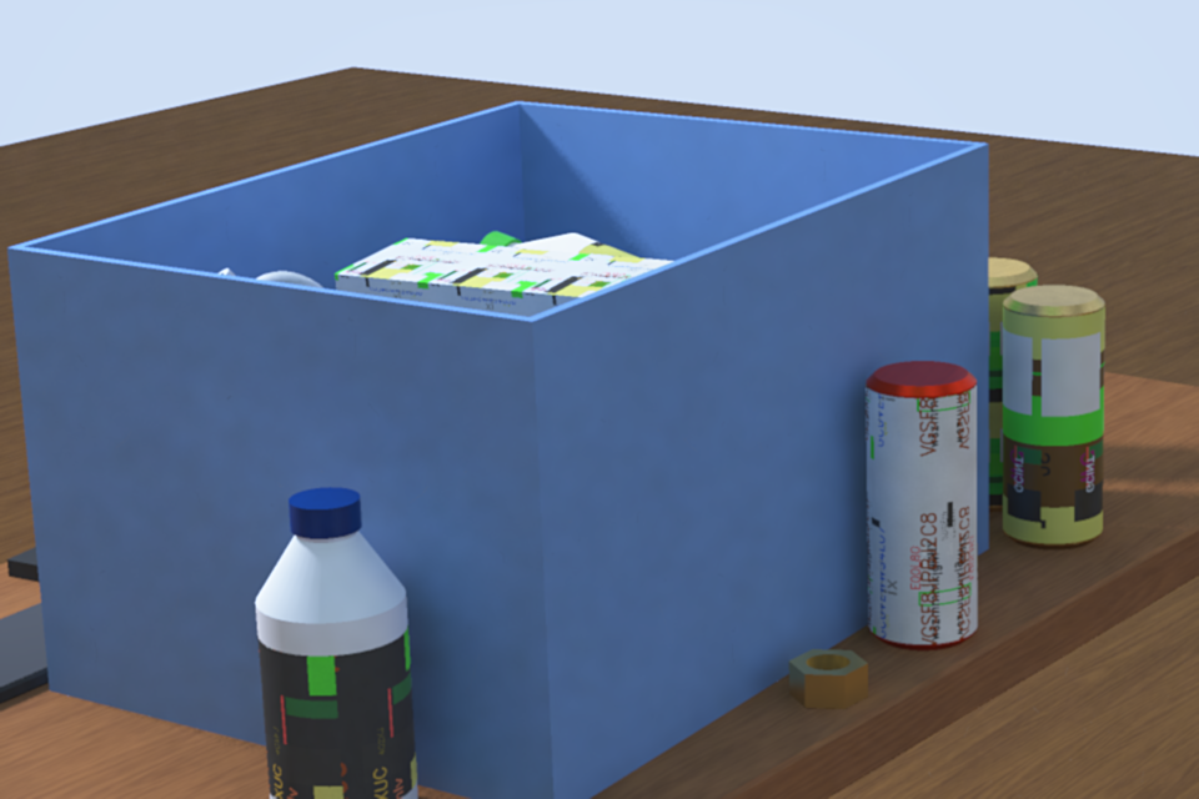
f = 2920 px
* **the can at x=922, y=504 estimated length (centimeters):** 14
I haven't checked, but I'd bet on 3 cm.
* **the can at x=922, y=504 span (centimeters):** 14
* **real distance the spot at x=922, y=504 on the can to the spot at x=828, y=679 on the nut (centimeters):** 10
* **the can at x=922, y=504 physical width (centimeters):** 5
